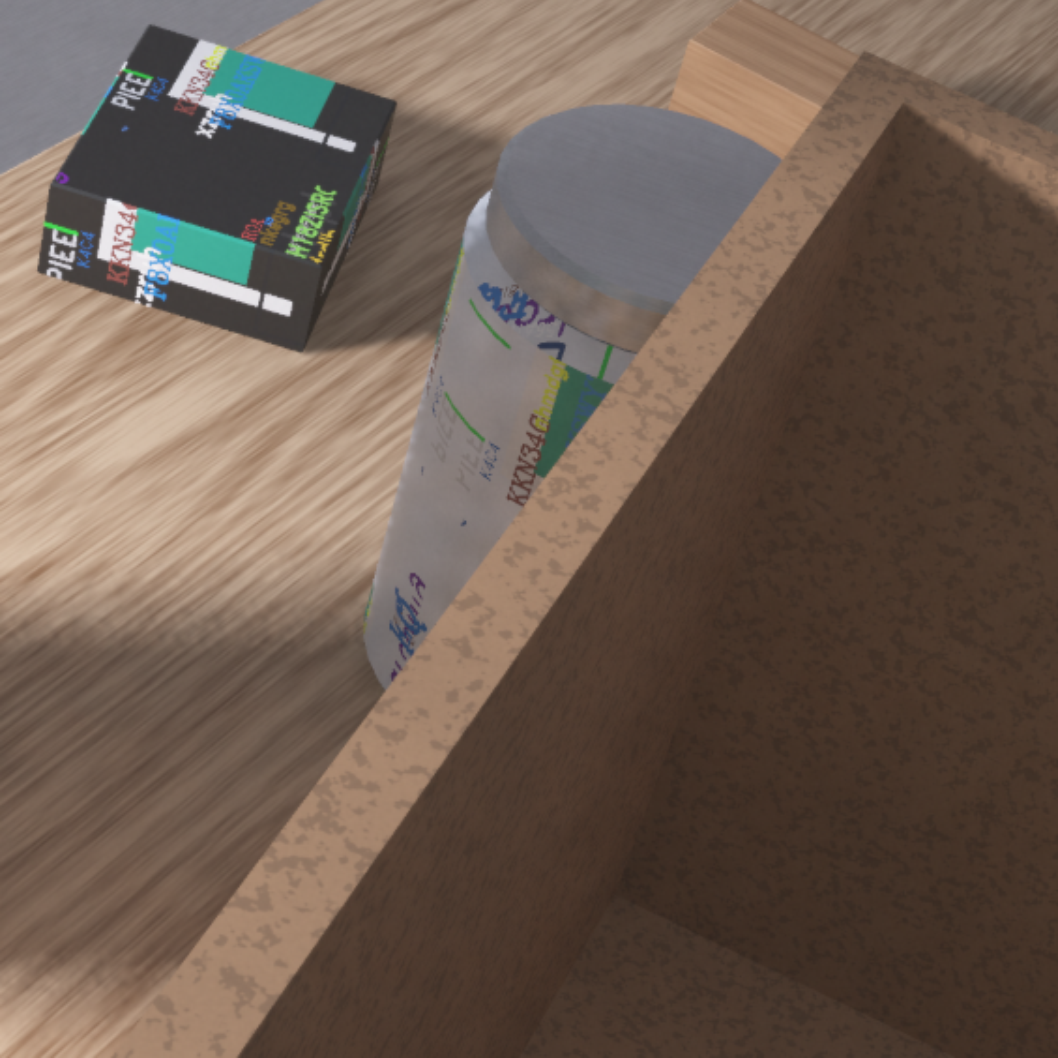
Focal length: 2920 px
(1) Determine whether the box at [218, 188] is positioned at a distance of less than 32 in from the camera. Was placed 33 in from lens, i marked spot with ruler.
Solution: no
